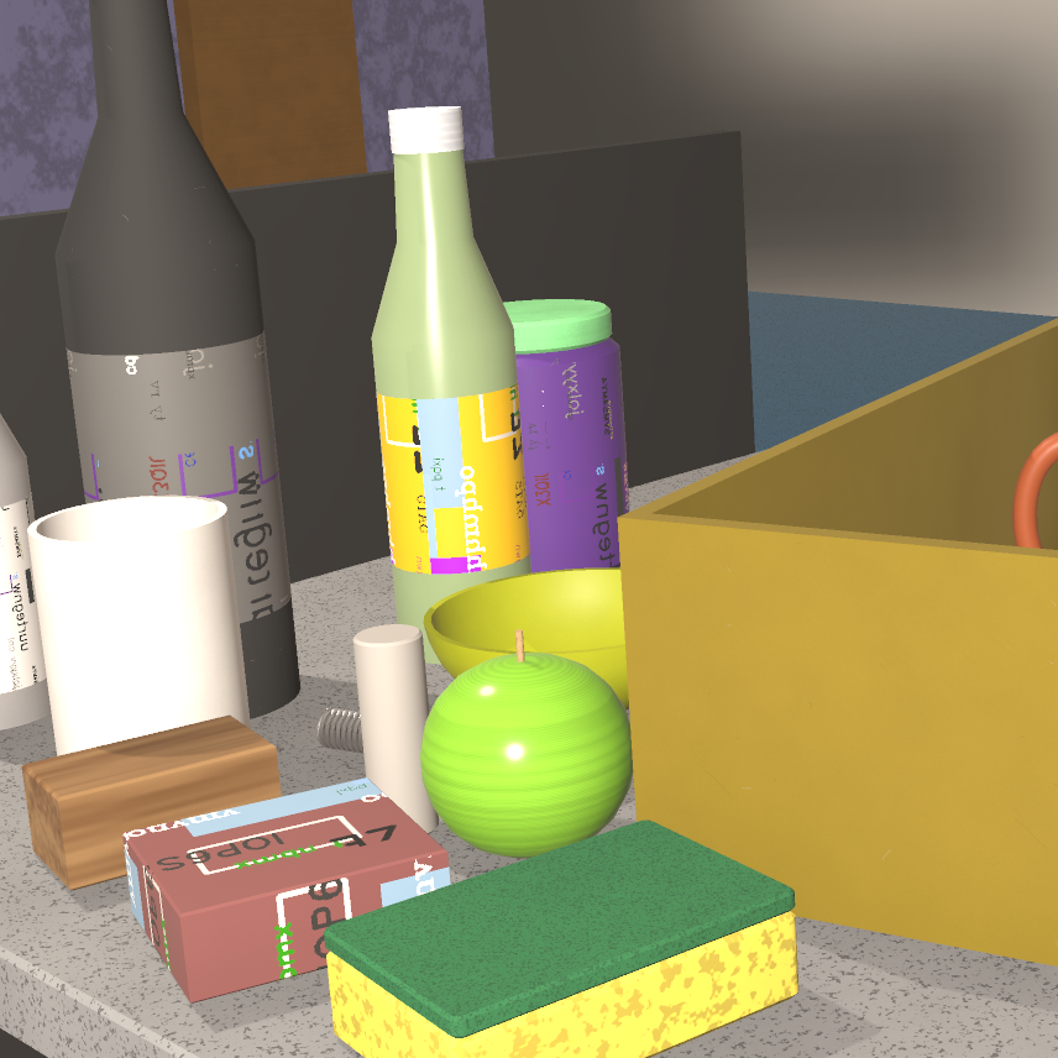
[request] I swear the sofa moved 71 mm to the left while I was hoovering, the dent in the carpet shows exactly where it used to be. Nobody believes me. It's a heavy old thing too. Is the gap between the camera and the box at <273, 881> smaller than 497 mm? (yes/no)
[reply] No
